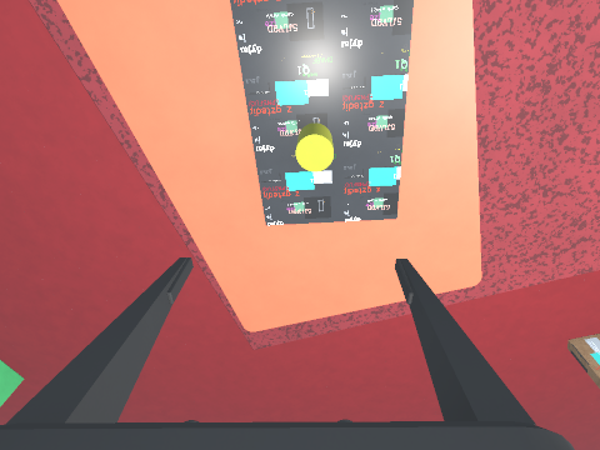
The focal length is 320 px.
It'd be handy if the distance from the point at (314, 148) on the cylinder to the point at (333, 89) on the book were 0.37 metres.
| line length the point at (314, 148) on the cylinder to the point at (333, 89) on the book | 0.07 metres |
